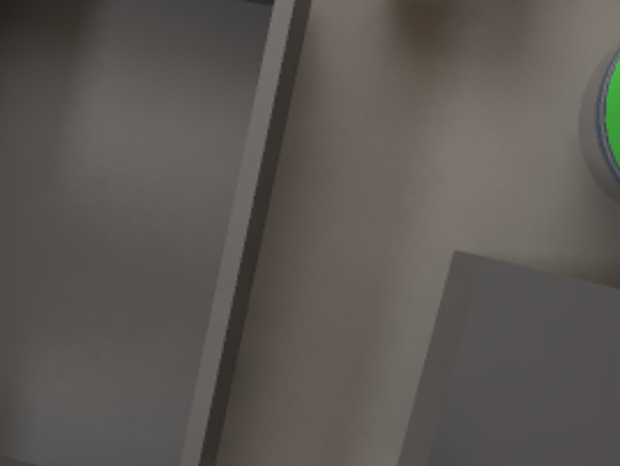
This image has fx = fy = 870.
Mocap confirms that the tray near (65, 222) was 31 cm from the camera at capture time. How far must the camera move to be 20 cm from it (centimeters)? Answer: 11 cm.
